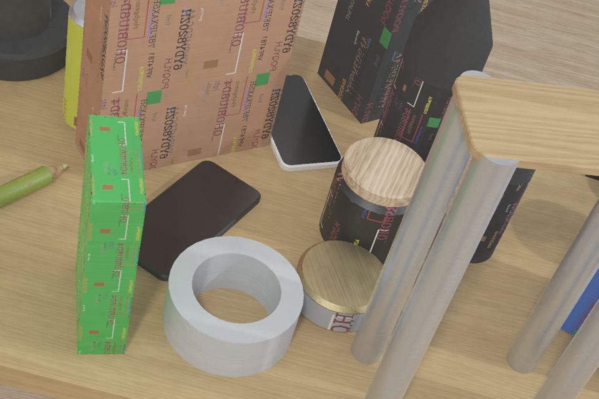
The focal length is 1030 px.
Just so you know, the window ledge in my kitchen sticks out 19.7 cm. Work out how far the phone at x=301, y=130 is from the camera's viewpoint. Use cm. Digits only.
108.5
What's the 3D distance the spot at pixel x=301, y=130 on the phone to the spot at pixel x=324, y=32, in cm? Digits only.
178.7
